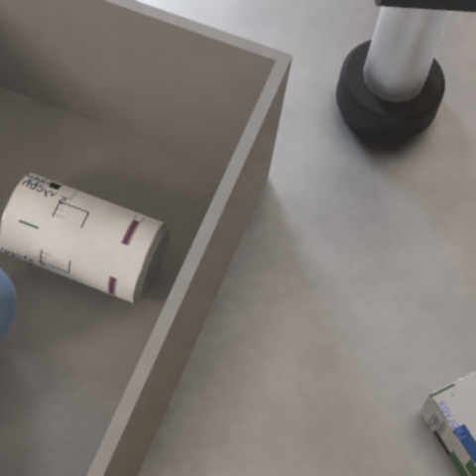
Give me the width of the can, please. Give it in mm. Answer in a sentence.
The width across the can works out to 64 millimetres.

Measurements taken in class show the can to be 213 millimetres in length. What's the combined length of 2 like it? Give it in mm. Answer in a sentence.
It works out to 426 millimetres.

